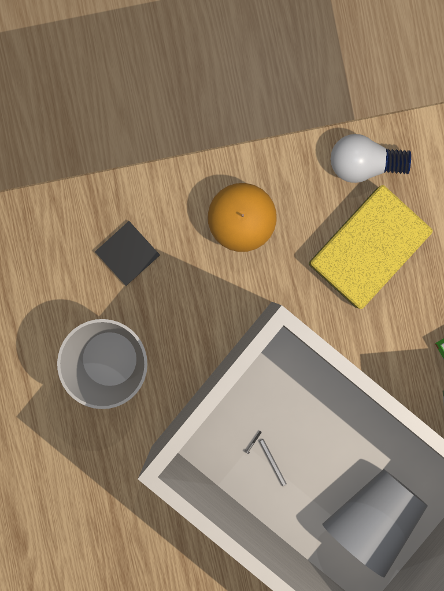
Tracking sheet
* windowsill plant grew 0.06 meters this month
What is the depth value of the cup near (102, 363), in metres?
1.3
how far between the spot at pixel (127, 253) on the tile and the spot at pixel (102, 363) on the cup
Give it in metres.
0.12
